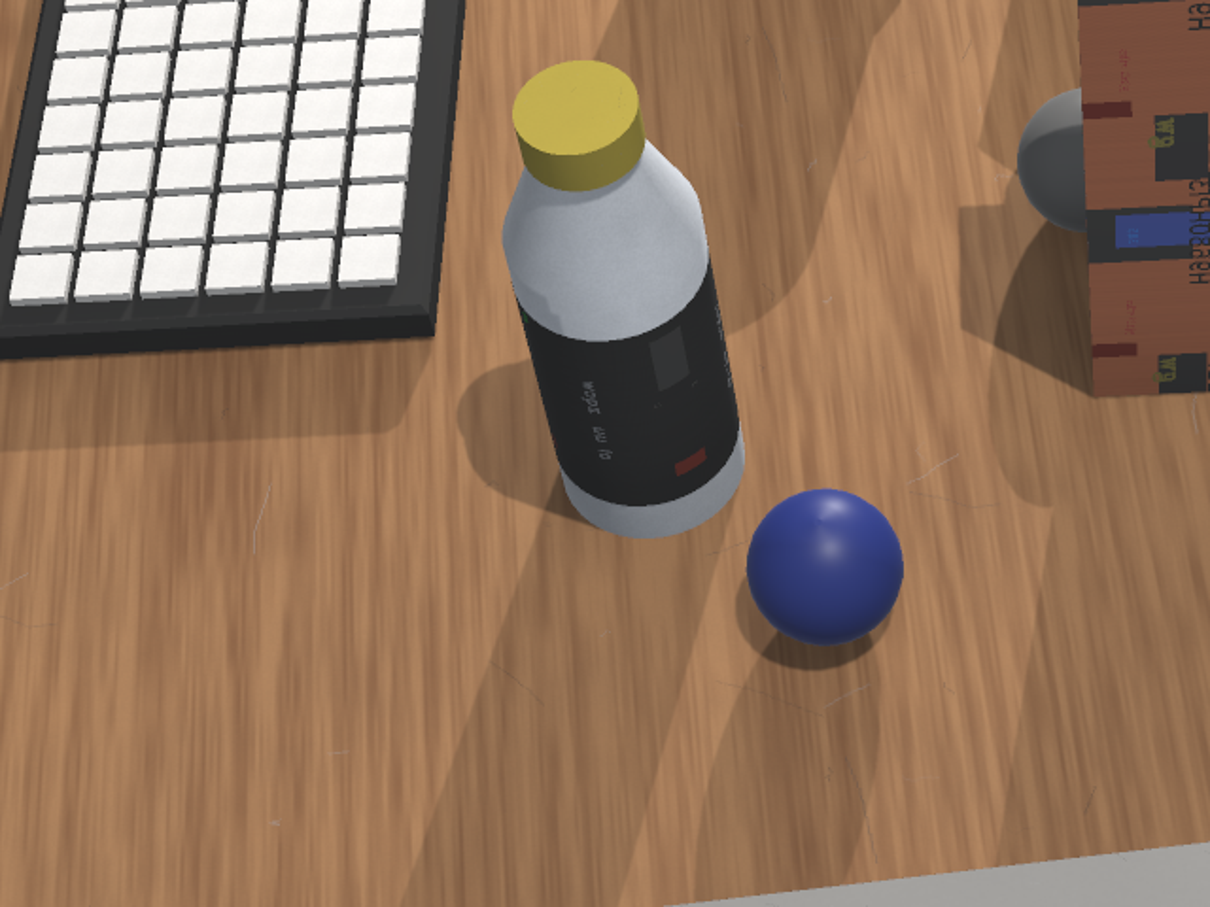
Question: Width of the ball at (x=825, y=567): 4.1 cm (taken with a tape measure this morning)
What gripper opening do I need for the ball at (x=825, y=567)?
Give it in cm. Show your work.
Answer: Physical size ≈ 4.1 cm (from the question)
So the width is 4.1 cm.
